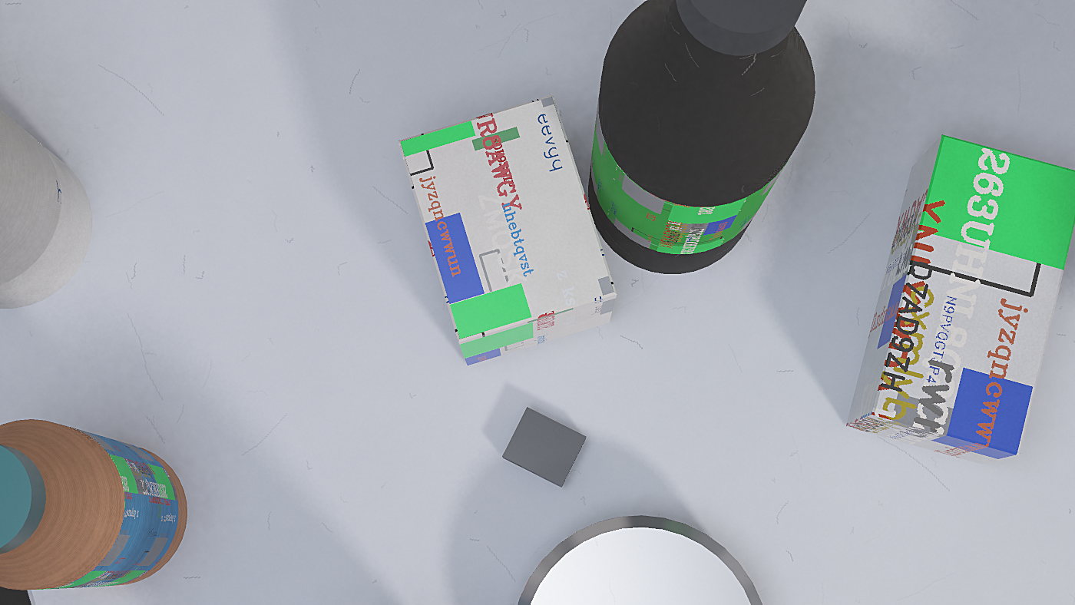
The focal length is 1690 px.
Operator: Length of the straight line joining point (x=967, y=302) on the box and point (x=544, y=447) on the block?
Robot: around 151 mm
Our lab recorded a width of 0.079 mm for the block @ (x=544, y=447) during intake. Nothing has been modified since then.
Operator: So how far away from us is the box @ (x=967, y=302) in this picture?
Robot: around 553 mm
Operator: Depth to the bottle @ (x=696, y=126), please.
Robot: around 442 mm
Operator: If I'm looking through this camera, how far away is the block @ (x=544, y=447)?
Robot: around 585 mm
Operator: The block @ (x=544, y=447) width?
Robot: 0.079 mm can't be right. It looks like about 23 mm.
